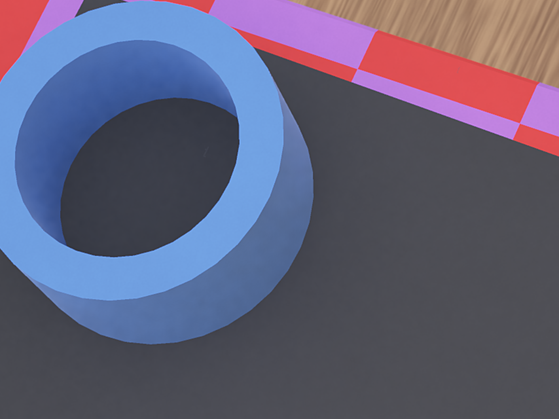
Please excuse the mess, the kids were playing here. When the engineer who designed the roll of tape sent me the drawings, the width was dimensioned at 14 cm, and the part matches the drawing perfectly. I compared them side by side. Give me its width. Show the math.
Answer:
Actual size ≈ 14.0 cm (from the question)
Answer: 14.0 cm
